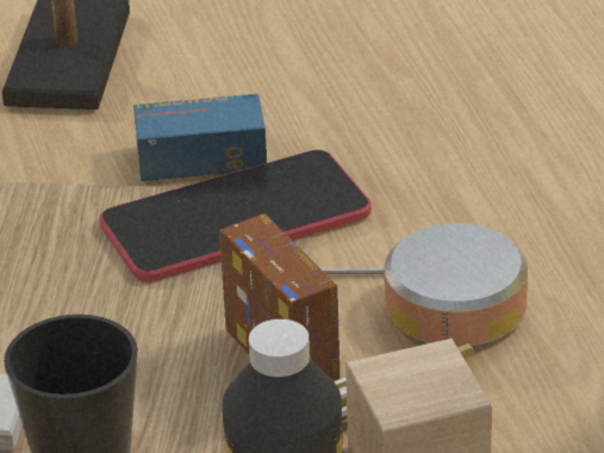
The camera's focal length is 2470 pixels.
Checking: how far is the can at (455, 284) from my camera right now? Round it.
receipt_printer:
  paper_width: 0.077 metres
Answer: around 1.4 metres
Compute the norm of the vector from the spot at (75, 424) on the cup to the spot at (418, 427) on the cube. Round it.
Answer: around 0.2 metres
